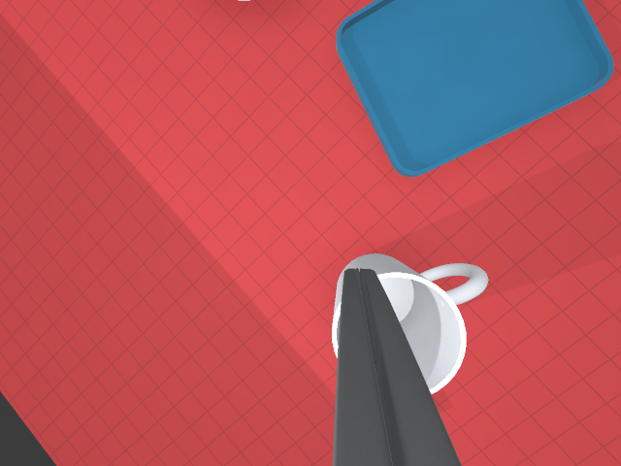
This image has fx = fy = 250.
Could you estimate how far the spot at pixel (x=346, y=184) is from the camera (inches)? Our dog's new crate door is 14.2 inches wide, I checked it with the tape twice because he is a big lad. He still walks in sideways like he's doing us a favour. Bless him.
9.7 inches
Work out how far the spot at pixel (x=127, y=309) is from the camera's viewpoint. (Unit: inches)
11.2 inches
